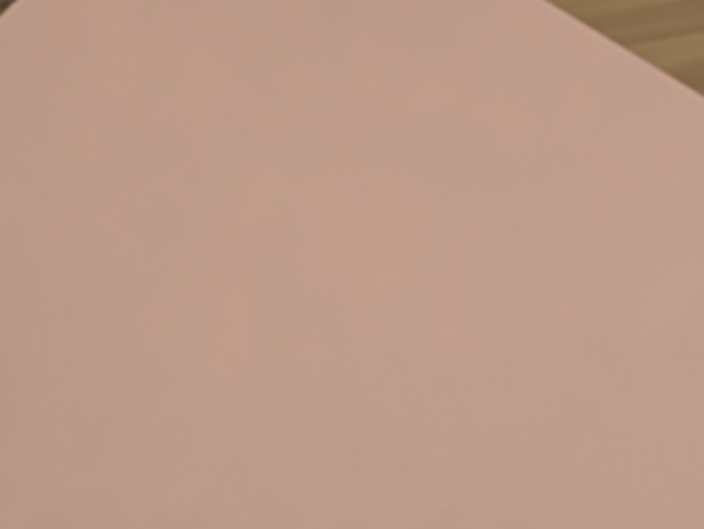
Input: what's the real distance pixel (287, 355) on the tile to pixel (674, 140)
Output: 5.3 cm
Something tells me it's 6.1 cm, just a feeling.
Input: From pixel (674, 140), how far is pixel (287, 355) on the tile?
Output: 5.3 cm
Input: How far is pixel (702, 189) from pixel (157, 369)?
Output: 6.6 cm
